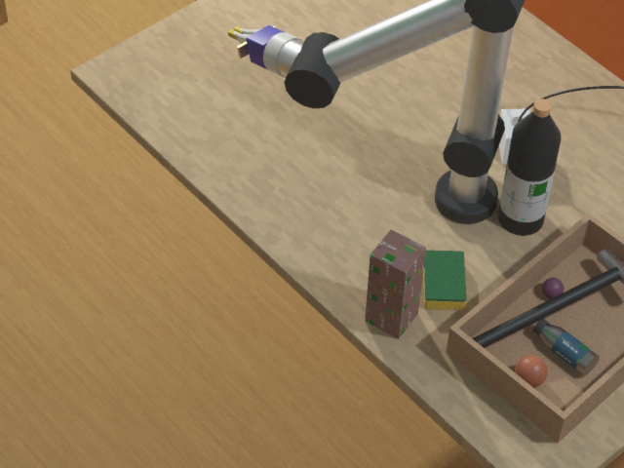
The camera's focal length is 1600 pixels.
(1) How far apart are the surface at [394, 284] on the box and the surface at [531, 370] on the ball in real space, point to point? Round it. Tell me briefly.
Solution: About 0.3 m.
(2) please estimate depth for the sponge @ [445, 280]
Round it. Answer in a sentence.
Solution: It's 2.9 m away.
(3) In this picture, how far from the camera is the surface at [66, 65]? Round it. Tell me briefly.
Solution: About 4.6 m.
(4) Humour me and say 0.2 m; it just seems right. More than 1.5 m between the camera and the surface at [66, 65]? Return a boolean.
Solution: true
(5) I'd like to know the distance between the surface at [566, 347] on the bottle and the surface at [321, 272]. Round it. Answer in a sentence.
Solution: It comes to 0.5 m.
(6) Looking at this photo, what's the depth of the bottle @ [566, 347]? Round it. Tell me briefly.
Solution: Estimated at 2.8 m.
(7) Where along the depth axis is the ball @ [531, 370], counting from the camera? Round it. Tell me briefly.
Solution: Maybe 2.8 m.
